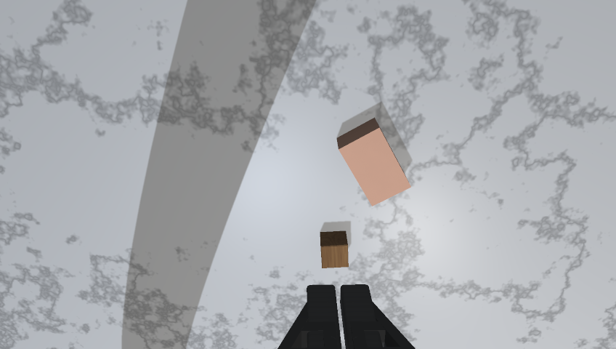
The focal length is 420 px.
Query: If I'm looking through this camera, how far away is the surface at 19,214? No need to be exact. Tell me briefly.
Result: Roughly 17 in from the viewpoint.
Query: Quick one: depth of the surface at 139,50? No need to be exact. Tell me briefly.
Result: 15 in.
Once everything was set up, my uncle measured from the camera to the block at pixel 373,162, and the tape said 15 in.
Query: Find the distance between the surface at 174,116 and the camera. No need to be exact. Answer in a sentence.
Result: The camera is 16 in from the surface at 174,116.
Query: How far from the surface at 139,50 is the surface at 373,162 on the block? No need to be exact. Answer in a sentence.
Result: I get 9 in.
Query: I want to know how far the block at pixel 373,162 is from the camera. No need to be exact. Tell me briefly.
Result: According to the information above, 15 in.
